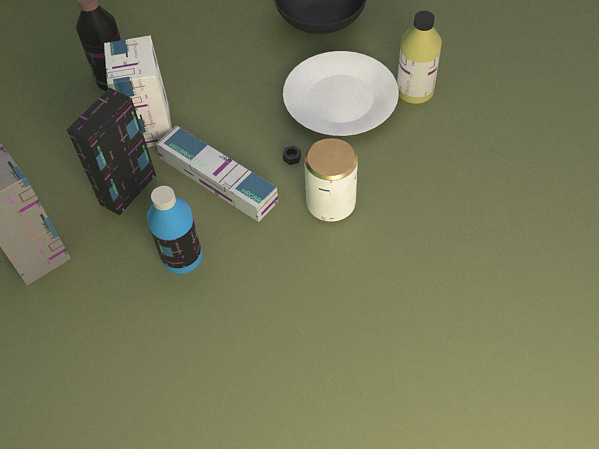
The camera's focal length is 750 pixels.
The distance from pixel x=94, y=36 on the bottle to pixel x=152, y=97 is 0.158 meters.
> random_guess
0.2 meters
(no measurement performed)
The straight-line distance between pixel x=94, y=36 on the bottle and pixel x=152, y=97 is 0.158 meters.
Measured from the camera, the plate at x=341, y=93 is 1.256 meters away.
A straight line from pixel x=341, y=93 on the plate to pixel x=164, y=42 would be 0.338 meters long.
